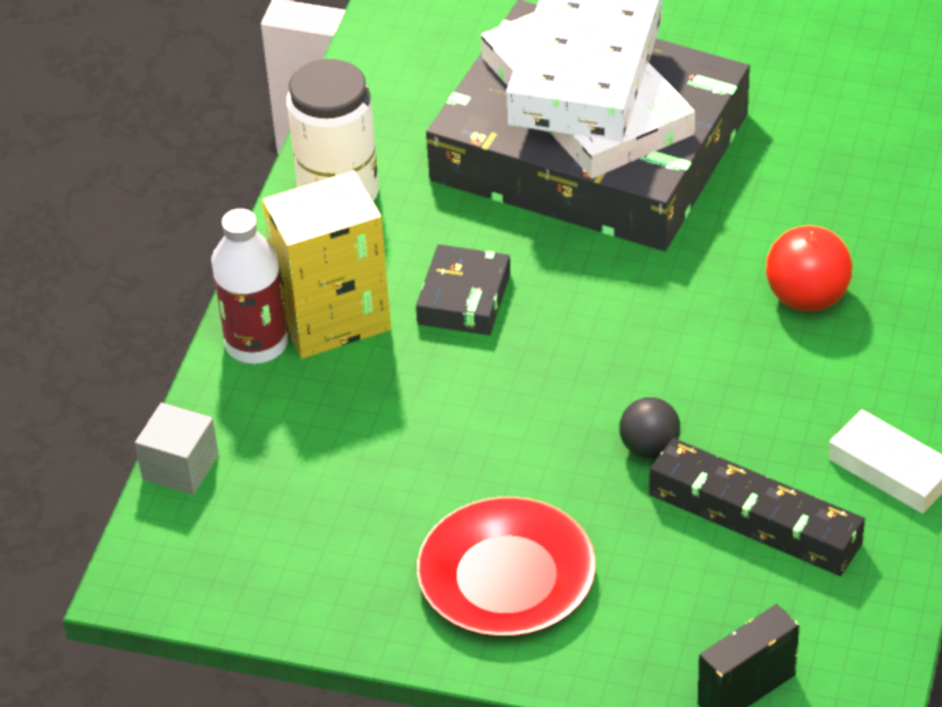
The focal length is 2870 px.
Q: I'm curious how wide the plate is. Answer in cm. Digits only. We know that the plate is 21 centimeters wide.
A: 21
